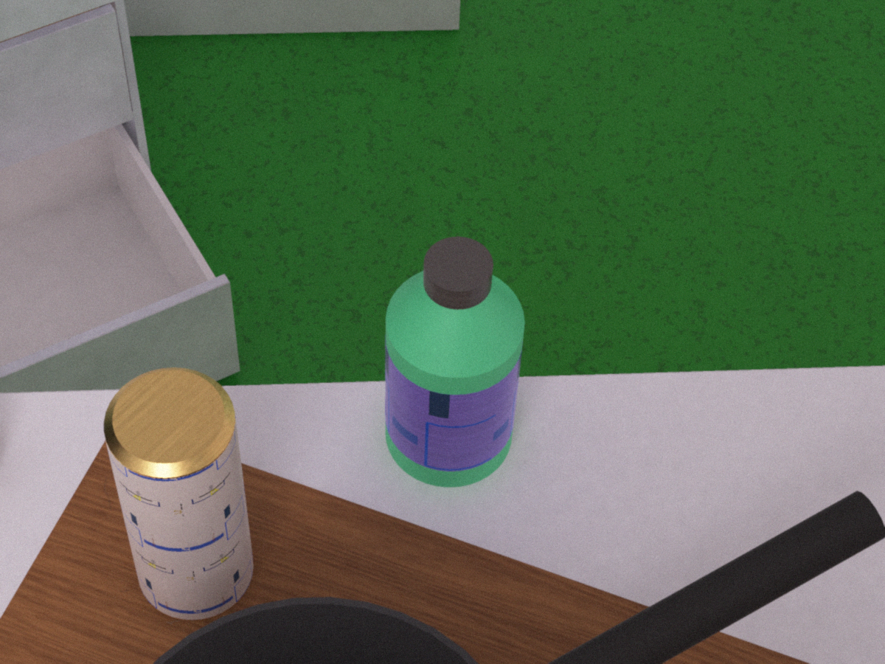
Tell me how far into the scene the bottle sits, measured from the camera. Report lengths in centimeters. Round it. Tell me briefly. I'd estimate 78 cm.
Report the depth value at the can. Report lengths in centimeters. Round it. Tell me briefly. Approximately 71 cm.
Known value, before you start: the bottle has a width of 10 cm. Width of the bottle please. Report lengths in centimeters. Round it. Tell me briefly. No need to estimate: it's 10 cm.
